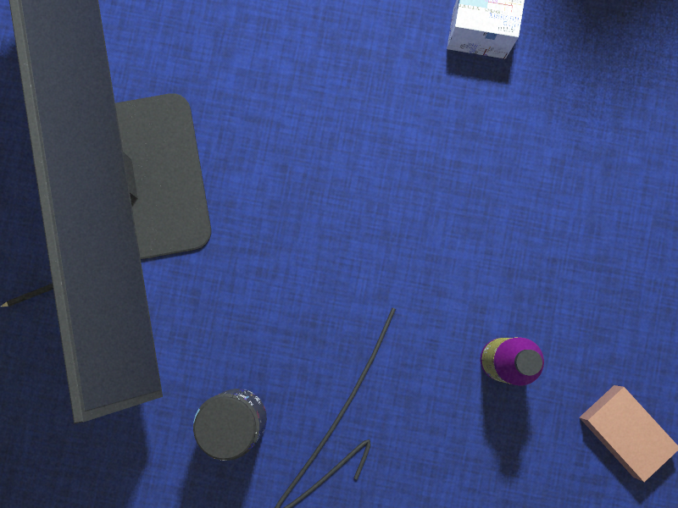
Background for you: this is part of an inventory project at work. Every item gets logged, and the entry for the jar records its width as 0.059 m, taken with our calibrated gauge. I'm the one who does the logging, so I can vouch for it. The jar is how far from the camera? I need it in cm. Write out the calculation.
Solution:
Physical size ≈ 5.9 cm (given)
Opposite edges: (206, 400), (252, 446)
Size in pixels = √((252 - 206)² + (446 - 400)²) = 65 px
Focal length ≈ 930 px
Depth = focal length · physical size / size in pixels = 930 · 5.9 / 65 = 84.4 cm
